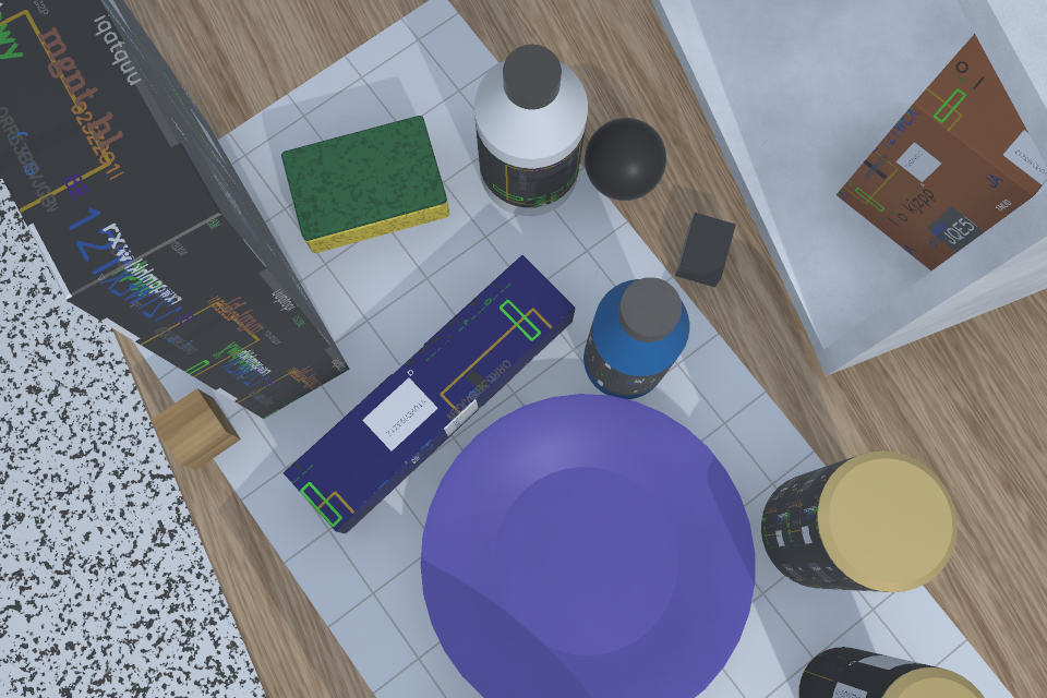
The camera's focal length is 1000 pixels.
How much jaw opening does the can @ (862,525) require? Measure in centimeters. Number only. 6
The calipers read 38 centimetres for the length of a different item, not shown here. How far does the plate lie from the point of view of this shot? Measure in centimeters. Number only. 58
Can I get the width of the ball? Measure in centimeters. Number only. 5
